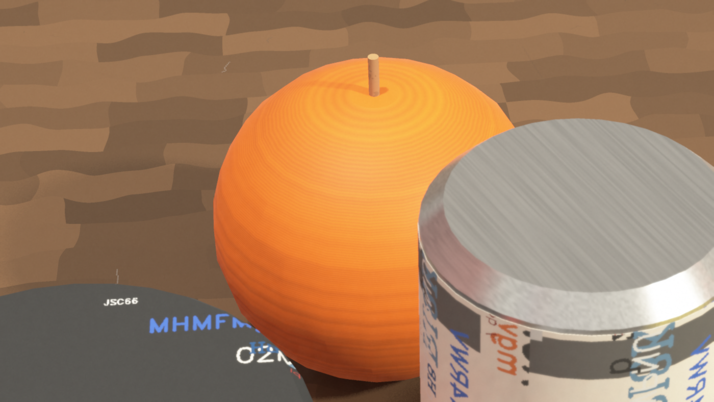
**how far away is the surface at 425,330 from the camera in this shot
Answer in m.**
0.304 m.

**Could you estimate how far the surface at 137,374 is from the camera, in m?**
0.303 m.

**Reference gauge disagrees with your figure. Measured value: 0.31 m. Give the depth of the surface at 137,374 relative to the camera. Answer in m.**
0.31 m.

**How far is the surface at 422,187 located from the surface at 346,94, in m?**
0.032 m.

